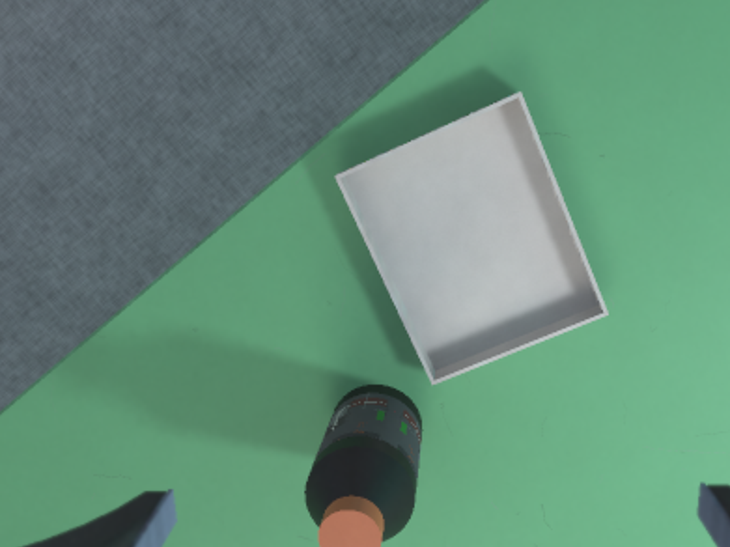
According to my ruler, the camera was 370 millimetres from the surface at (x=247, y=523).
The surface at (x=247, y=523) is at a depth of 370 millimetres.
